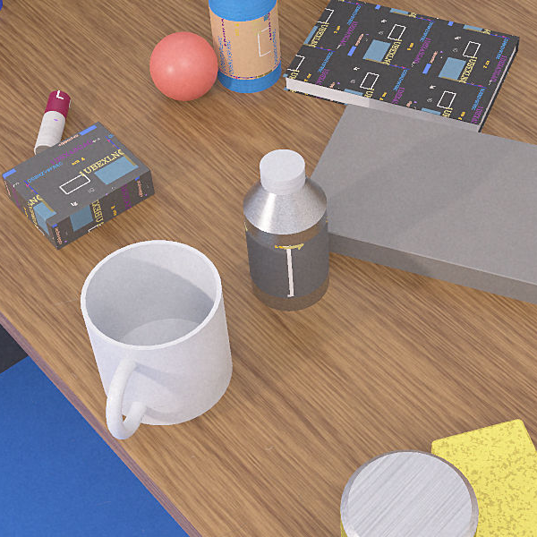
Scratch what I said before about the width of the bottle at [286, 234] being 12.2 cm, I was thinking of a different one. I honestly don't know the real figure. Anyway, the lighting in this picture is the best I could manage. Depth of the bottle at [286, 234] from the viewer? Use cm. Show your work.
Actual size ≈ 5.6 cm
Opposite edges: (245, 234), (327, 226)
Size in the image = √((327 − 245)² + (234 − 226)²) = 82 px
Focal length ≈ 1210 px
Depth = focal length × actual size / size in the image = 1210 × 5.6 / 82 = 82.6 cm
